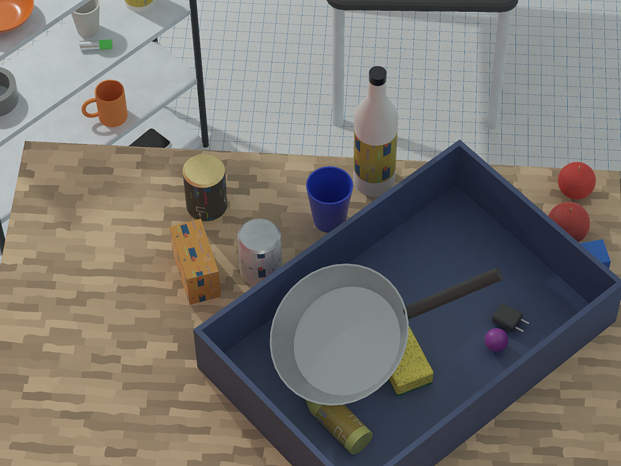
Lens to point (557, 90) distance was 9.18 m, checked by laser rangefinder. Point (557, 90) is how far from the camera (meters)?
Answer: 9.18 m
